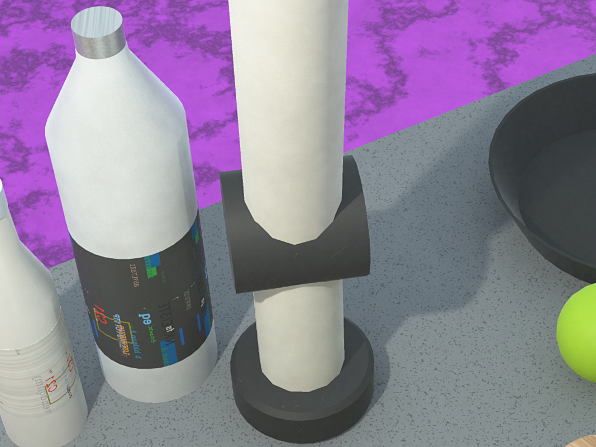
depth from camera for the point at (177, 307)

~88.5 cm

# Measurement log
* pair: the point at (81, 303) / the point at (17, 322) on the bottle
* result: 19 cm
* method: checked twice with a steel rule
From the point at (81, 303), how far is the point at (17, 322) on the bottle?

19 cm

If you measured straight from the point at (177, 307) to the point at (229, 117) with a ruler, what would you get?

~167.4 cm

